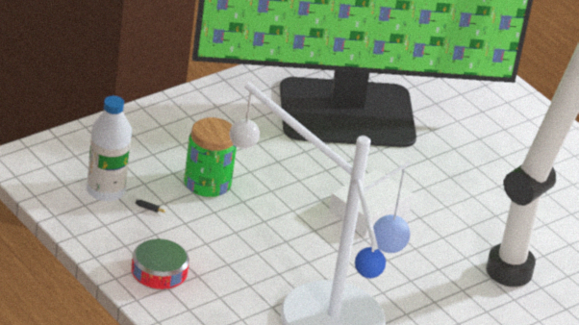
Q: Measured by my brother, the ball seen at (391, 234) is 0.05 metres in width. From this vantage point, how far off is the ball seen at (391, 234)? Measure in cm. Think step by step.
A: Physical size ≈ 5.0 cm (as stated)
Opposite edges: (375, 237), (409, 229)
Size in the image = √((409 - 375)² + (237 - 229)²) = 35 px
Focal length ≈ 2370 px
Depth = focal length · physical size / size in the image = 2370 · 5.0 / 35 = 338.6 cm
